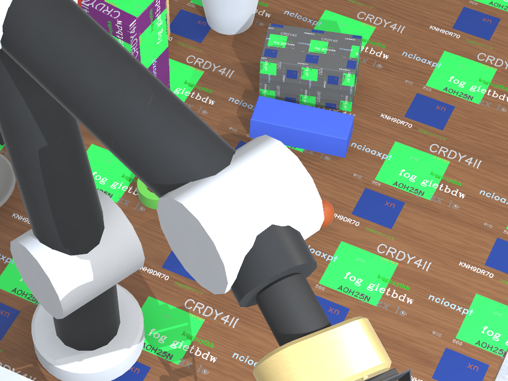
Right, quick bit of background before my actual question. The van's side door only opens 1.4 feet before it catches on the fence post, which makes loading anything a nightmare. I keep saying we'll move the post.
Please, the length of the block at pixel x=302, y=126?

About 0.4 feet.

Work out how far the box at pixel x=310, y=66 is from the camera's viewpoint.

About 6 feet.

